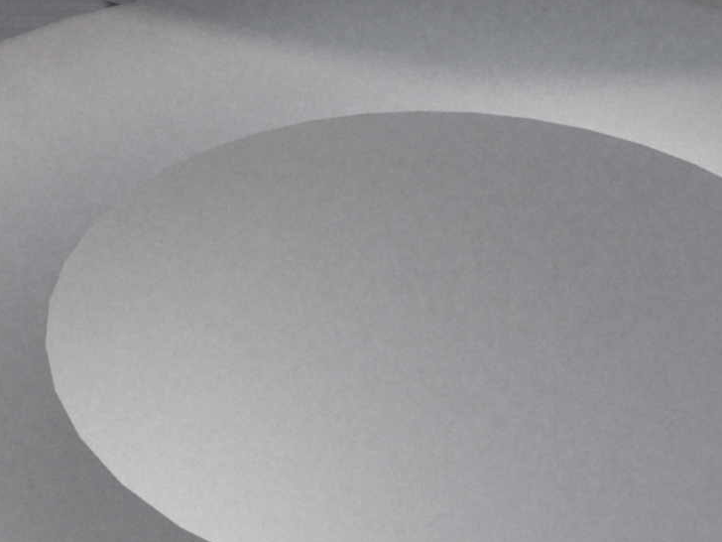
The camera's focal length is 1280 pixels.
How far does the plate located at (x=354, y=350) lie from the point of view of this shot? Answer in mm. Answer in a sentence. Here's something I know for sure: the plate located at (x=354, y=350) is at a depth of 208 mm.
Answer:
The plate located at (x=354, y=350) is at a depth of 208 mm.
